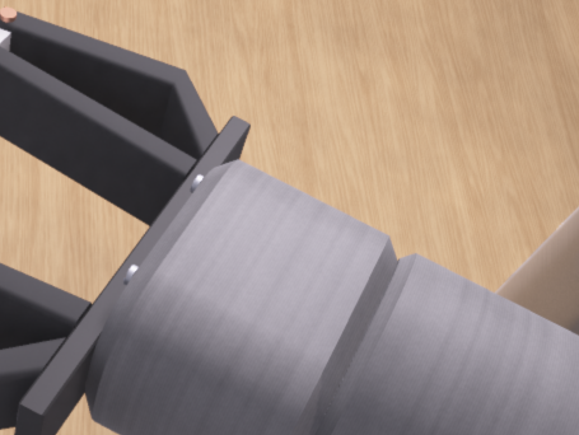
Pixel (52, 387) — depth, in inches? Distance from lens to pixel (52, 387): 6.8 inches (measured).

6.8

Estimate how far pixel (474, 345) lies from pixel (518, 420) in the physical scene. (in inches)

0.6

